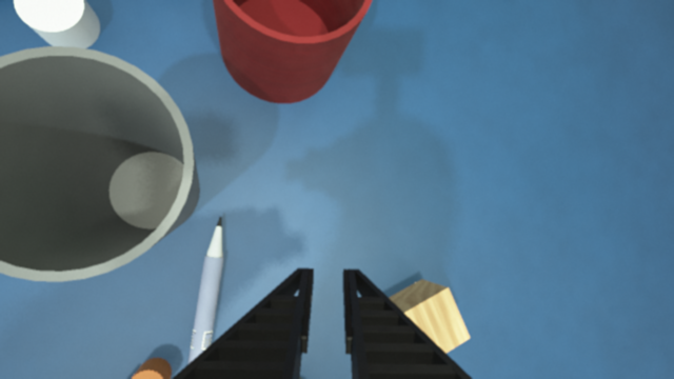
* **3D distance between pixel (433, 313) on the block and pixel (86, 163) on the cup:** 20.5 cm
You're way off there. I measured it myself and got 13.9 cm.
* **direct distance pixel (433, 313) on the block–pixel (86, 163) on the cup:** 13.9 cm
